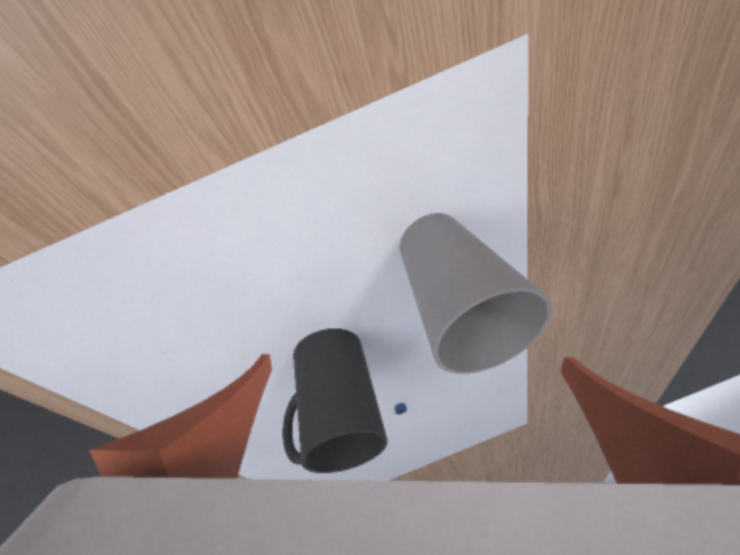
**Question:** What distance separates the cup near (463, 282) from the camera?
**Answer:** The camera is 7.6 inches from the cup near (463, 282).

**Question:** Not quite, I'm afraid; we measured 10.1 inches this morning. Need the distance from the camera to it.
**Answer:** It's 10.1 inches, as stated.

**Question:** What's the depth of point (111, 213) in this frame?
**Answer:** It's 11 inches away.

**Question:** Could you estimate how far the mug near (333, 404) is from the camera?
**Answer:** 13.8 inches from the camera.

